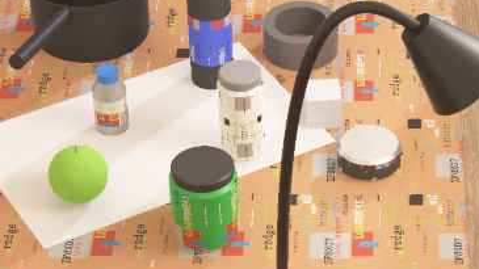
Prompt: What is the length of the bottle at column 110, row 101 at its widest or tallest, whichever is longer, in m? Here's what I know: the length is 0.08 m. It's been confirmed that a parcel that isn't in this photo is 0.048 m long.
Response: 0.08 m.

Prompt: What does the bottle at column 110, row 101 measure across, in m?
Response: 0.04 m.

